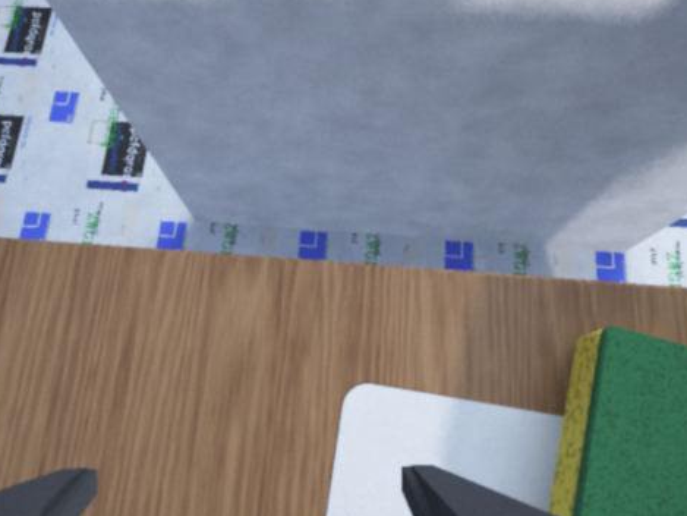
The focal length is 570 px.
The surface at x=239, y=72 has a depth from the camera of 0.62 m.
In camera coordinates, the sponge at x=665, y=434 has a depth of 0.22 m.
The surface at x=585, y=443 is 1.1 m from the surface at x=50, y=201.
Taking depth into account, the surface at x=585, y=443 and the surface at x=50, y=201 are 1.1 m apart.
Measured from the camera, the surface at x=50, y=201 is 1.07 m away.
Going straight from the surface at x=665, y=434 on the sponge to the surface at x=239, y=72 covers 0.52 m.
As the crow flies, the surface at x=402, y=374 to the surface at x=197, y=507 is 0.1 m.
